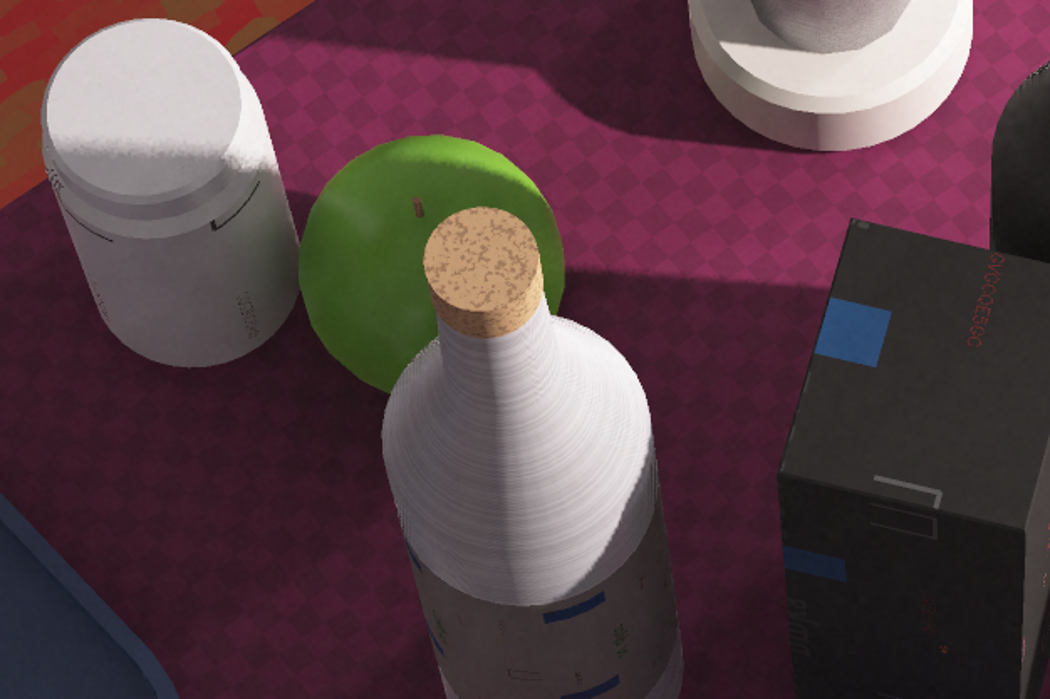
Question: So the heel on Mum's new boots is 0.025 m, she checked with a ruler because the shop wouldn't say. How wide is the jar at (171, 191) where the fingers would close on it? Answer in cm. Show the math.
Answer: Depth ≈ 156.4 cm
Edge pixels: (69, 231), (274, 154)
Span in pixels = √((274 - 69)² + (231 - 154)²) = 219 px
Focal length ≈ 5110 px
Physical span = depth × span in pixels / focal length = 156.4 × 219 / 5110 = 6.7 cm
